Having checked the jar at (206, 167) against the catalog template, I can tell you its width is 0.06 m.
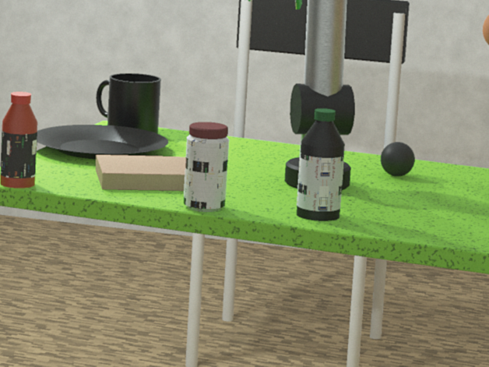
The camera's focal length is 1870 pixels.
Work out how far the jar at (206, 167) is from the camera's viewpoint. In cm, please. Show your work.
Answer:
True size ≈ 6.0 cm, as given
Endpoints: (185, 165), (227, 168)
Size in the image = √((227 - 185)² + (168 - 165)²) = 42 px
Depth = focal length · true size / size in the image = 1870 · 6.0 / 42 = 267.1 cm
